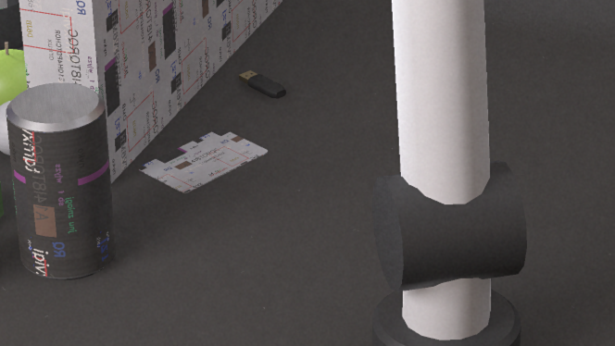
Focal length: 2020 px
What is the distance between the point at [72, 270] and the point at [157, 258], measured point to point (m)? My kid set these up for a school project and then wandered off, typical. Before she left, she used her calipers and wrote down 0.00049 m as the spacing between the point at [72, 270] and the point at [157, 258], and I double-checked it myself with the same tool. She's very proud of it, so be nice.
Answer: 0.00049 m can't be right. It looks like about 0.06 m.
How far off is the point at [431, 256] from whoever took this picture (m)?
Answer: I'd estimate 1.2 m.
